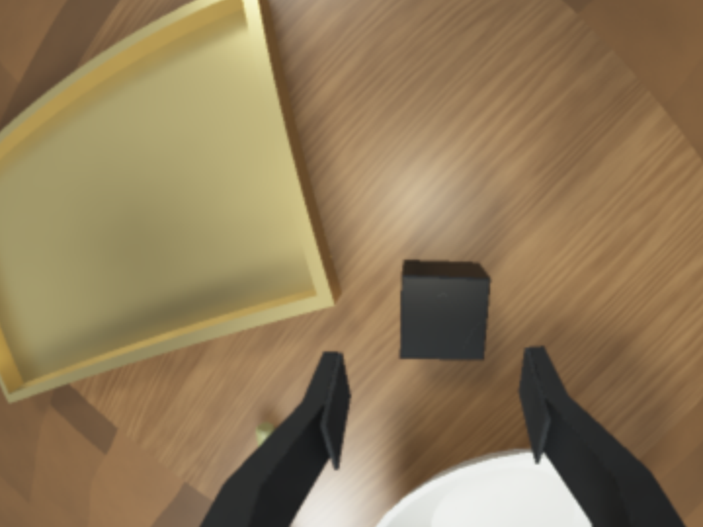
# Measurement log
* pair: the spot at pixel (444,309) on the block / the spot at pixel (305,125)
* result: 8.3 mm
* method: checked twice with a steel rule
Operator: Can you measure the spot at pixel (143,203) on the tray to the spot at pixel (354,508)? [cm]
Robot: 16.6 cm
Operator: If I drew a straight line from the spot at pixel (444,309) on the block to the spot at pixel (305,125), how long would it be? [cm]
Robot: That 8.3 mm doesn't fit this picture. I'd estimate 8.3 cm.
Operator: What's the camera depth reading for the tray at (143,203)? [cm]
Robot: 16.6 cm
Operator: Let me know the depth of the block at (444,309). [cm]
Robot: 13.2 cm
